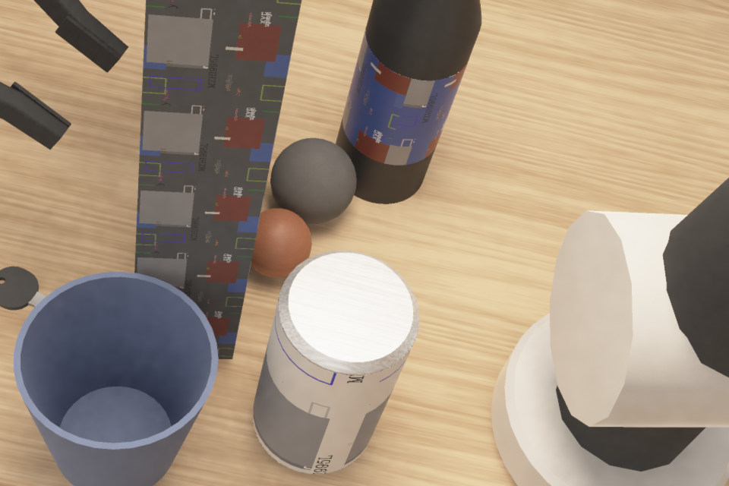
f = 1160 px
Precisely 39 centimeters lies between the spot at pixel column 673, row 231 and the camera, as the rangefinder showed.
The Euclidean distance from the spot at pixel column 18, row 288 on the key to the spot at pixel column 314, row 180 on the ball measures 13.2 centimeters.
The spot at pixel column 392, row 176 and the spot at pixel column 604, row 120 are 13.8 centimeters apart.
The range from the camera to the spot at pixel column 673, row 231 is 39 centimeters.
